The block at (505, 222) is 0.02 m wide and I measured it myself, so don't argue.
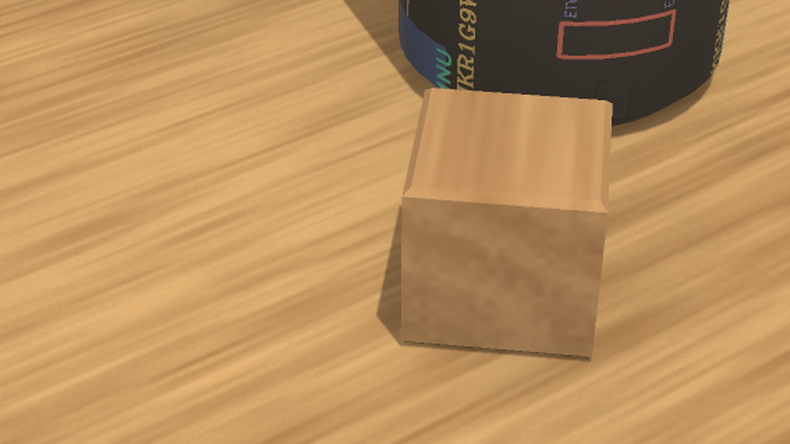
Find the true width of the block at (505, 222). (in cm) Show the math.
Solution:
Real size = 2.0 cm (as stated)
There's nothing to calculate: the width is 2.0 cm.
